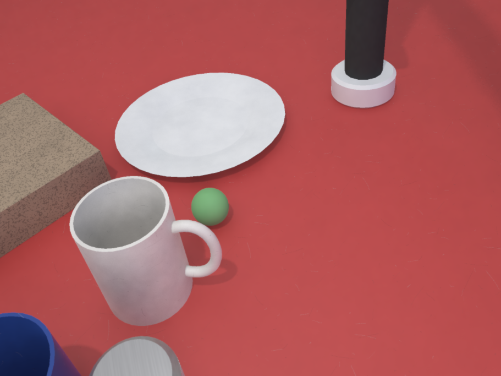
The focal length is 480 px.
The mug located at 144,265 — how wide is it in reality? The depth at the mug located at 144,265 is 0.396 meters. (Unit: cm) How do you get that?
Depth: about 39.6 cm (from the question)
Endpoints: (99, 287), (172, 209)
Span in the image = sqrt((172 - 99)^2 + (287 - 209)^2) = 107 px
Actual span = depth * span in the image / focal length = 39.6 * 107 / 480 = 8.8 cm
